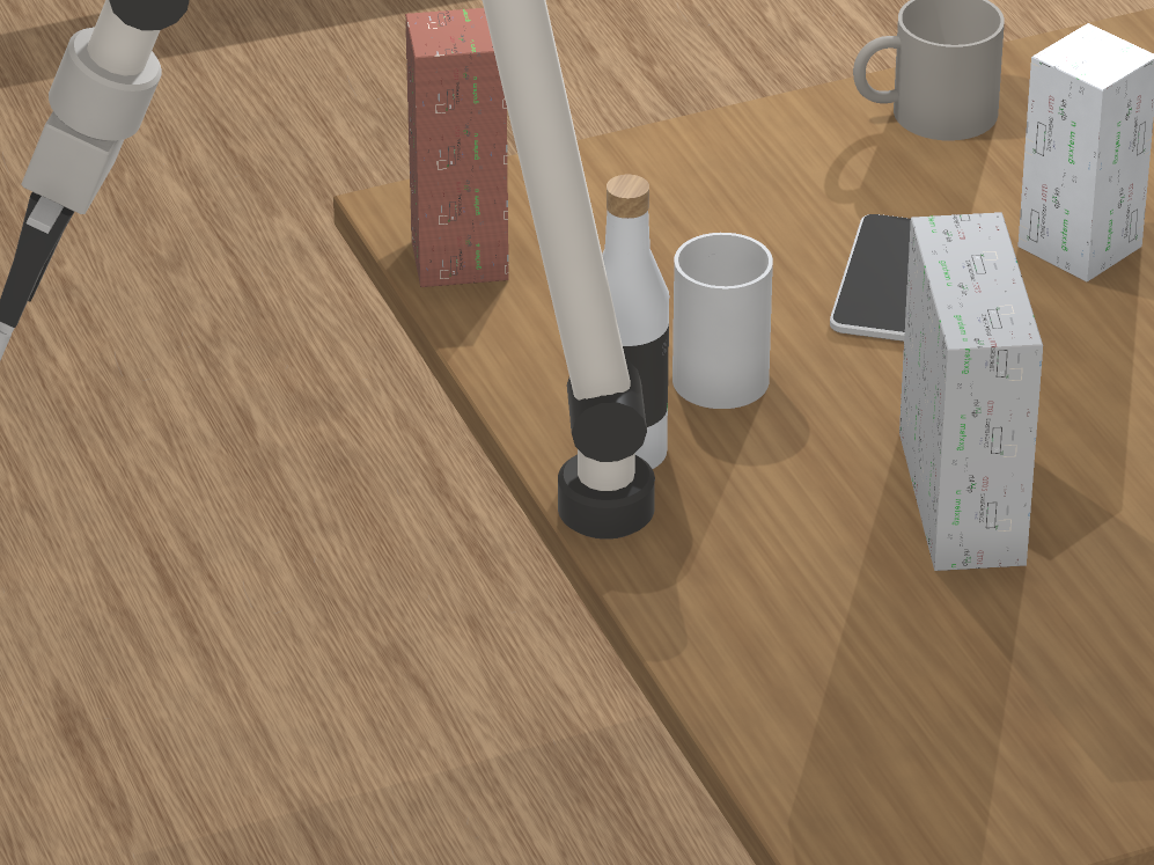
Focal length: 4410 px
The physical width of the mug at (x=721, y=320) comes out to 0.07 m.
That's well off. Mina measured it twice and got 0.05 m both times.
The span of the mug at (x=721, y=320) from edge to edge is 0.05 m.
